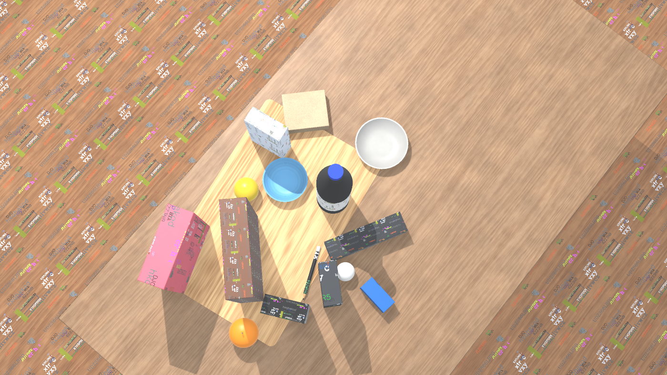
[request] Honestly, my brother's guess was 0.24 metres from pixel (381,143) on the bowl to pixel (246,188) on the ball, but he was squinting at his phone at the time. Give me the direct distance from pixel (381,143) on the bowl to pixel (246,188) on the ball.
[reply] 0.34 metres
